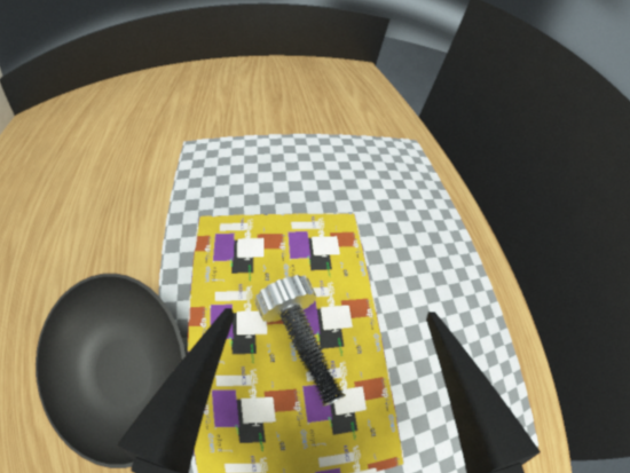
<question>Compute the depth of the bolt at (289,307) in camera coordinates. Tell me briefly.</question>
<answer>Estimated at 16.2cm.</answer>
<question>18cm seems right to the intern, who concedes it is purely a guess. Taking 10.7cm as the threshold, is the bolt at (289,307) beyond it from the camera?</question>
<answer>yes</answer>
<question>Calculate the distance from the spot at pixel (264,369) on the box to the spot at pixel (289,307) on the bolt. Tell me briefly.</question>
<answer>Approximately 4.7cm.</answer>
